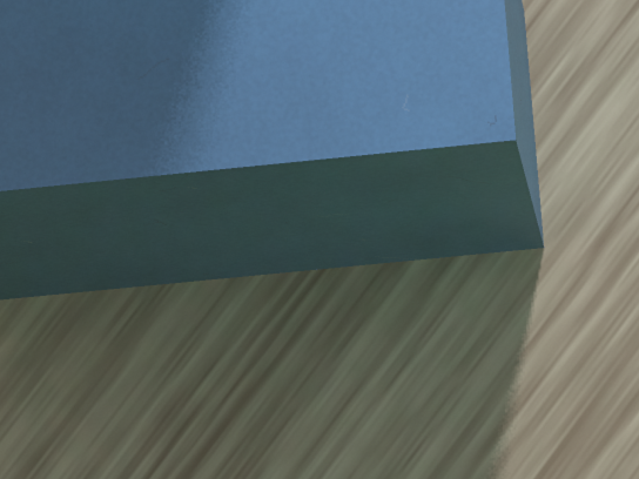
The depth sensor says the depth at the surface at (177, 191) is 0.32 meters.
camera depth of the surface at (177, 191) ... 0.32 meters
